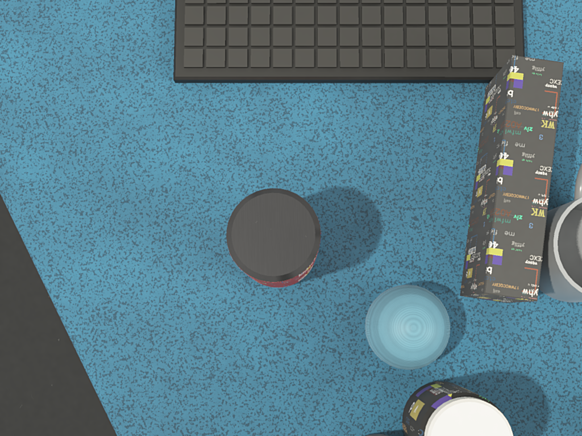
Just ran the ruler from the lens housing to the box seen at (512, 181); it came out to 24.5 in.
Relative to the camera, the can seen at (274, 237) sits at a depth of 22.8 in.
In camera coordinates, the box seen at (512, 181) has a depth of 24.5 in.
